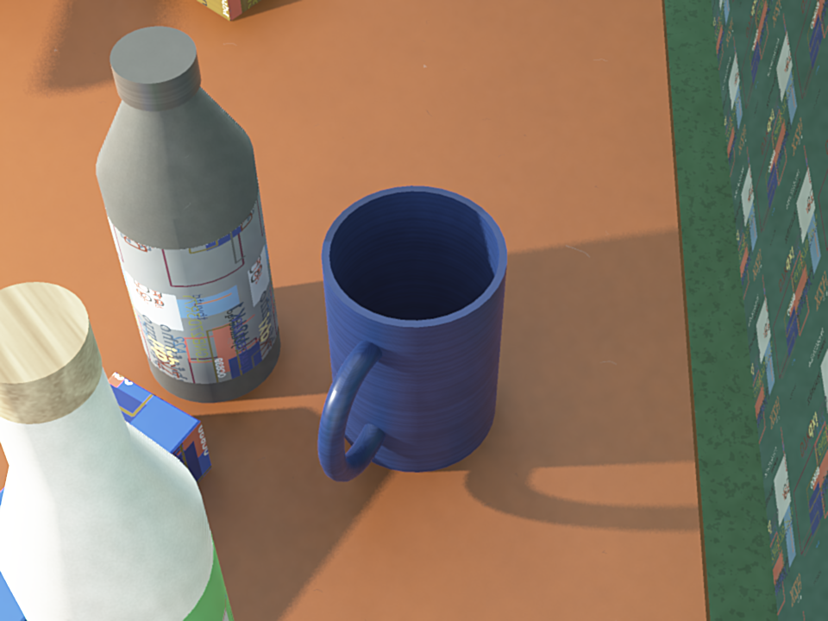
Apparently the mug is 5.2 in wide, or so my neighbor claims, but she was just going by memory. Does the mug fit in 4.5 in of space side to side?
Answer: Yes.
